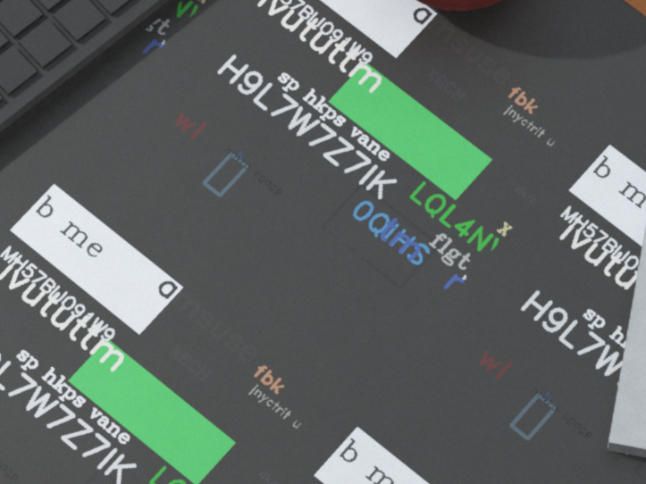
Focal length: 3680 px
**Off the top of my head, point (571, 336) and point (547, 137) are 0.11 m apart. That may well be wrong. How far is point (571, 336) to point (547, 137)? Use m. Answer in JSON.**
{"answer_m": 0.09}

